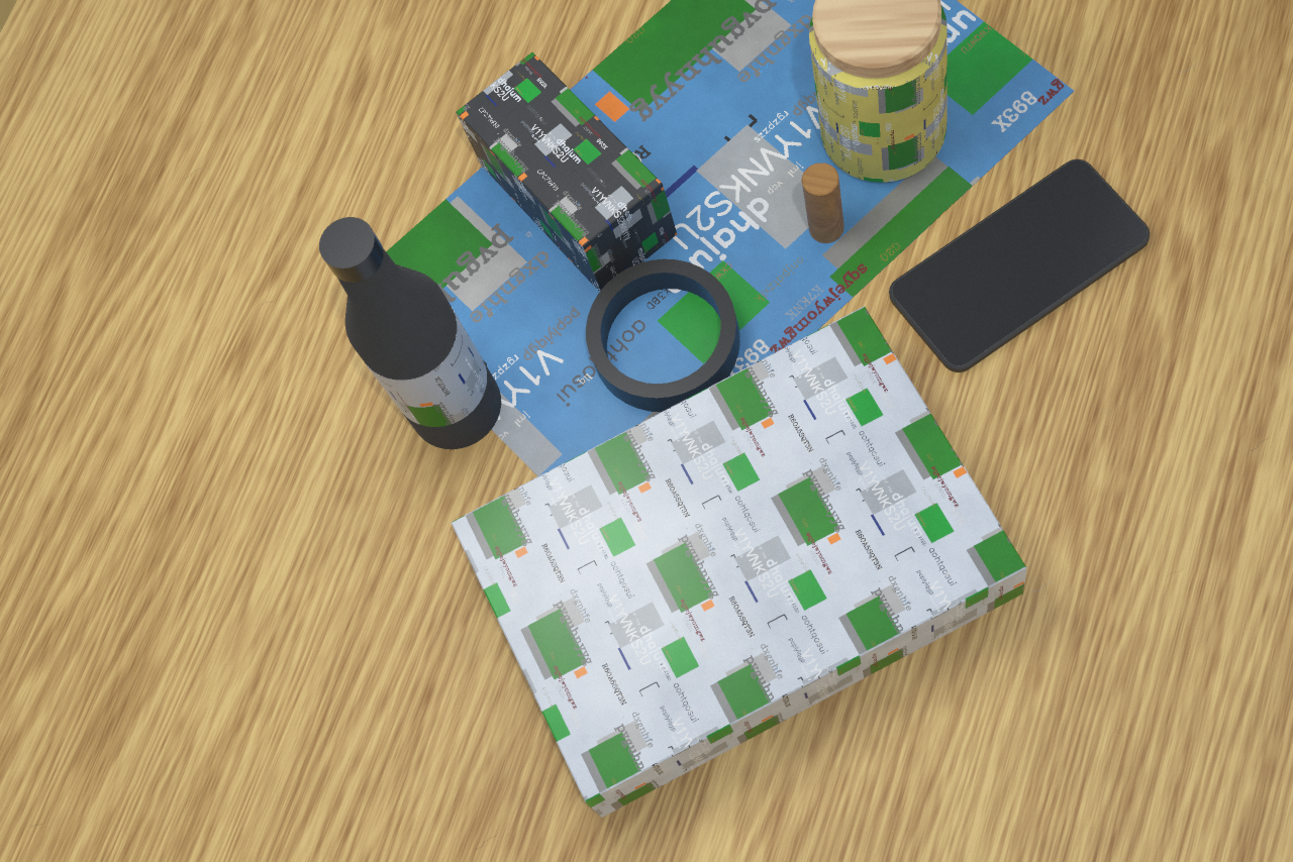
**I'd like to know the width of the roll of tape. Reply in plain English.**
Edge to edge, the roll of tape spans 9.5cm.

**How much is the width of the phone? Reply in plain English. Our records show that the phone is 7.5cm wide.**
For the phone, the width is 7.5cm.

